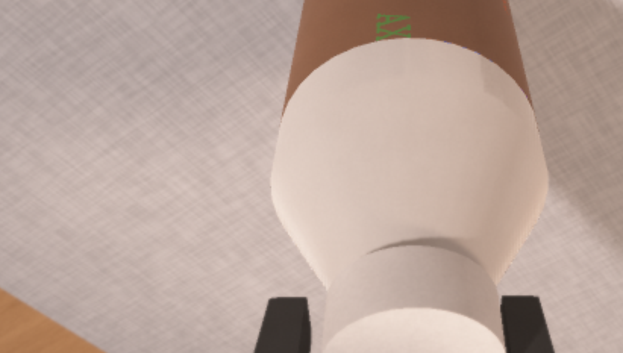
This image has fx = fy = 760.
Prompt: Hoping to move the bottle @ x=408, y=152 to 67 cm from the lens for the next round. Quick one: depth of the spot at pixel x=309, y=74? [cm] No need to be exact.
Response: 15

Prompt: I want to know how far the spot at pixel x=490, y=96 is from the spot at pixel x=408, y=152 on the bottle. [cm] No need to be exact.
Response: 2

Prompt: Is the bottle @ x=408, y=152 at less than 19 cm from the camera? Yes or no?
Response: yes

